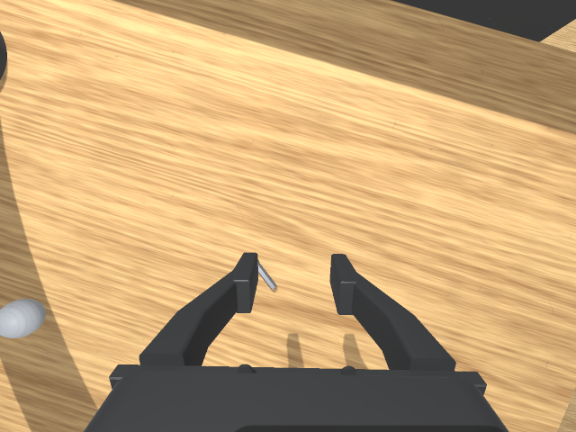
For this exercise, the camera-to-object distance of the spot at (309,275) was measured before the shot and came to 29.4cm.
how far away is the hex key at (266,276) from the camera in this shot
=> 28.9cm
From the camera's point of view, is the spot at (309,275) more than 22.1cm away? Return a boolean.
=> true
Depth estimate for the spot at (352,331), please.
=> 29.6cm
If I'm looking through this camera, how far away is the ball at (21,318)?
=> 27.7cm
